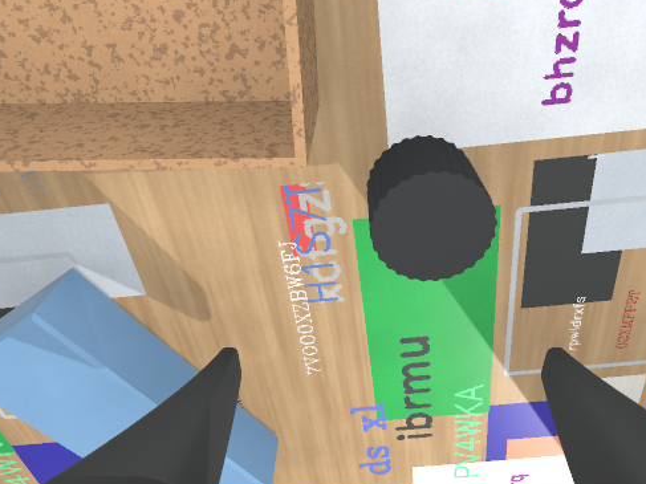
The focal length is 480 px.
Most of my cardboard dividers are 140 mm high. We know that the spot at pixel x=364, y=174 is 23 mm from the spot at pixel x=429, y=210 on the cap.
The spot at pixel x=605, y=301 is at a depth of 124 mm.
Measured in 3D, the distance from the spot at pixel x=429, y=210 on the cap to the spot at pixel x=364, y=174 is 23 mm.
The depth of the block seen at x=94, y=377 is 118 mm.
